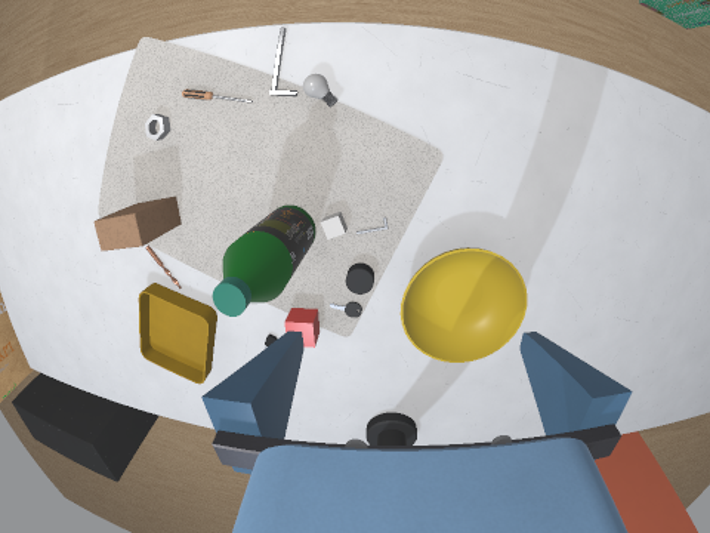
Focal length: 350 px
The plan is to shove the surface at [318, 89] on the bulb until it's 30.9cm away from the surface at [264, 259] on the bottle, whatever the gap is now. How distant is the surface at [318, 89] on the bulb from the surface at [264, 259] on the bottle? 20.1cm
